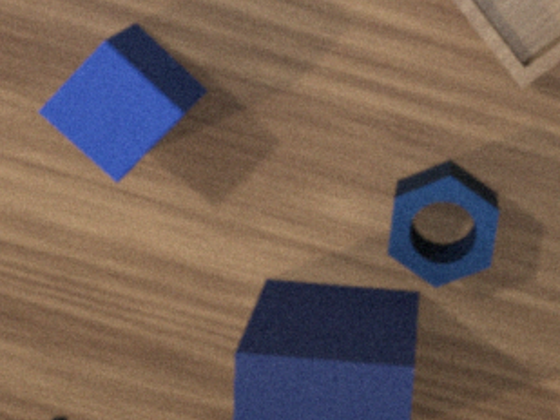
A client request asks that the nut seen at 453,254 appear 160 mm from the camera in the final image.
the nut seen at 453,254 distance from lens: 251 mm.
